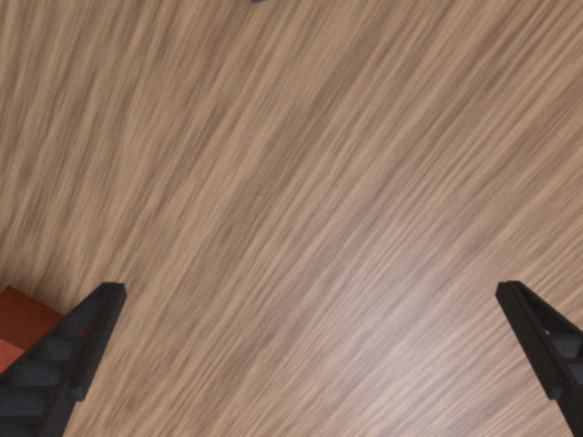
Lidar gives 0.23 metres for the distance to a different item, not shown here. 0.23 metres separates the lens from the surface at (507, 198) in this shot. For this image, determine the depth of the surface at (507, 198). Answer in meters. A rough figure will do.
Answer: 0.23 metres
